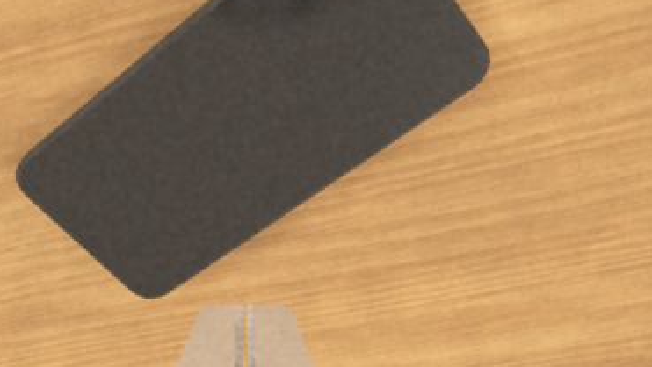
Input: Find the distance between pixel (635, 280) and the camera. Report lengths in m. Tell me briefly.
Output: Measured from the camera, pixel (635, 280) is 0.265 meters away.
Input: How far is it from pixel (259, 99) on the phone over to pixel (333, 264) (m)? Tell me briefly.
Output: The distance from pixel (259, 99) on the phone to pixel (333, 264) is 0.075 meters.
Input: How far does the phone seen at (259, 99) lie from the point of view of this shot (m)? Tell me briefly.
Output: The phone seen at (259, 99) is at a depth of 0.209 meters.
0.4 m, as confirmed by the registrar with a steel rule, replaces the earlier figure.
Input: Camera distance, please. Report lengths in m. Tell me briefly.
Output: The camera sees the phone seen at (259, 99) at a depth of 0.4 meters.
